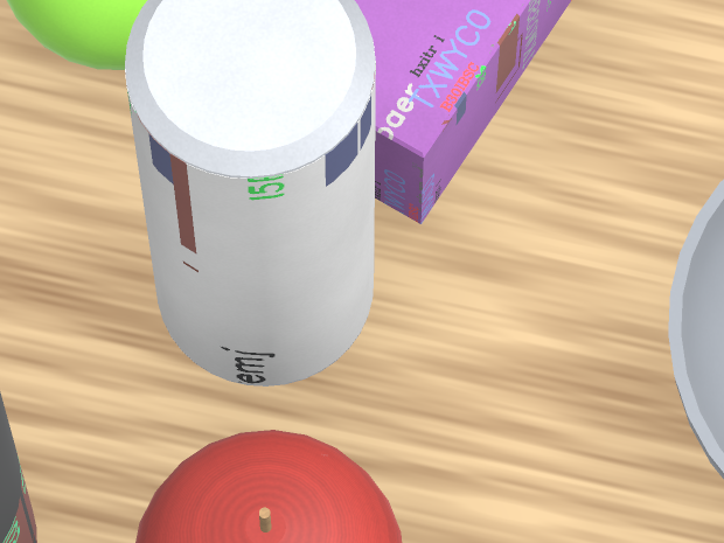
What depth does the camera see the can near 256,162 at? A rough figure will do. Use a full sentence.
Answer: The depth of the can near 256,162 is 74 centimetres.
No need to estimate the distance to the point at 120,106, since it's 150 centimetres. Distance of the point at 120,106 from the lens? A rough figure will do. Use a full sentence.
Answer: The distance between the lens and the point at 120,106 is 150 centimetres.
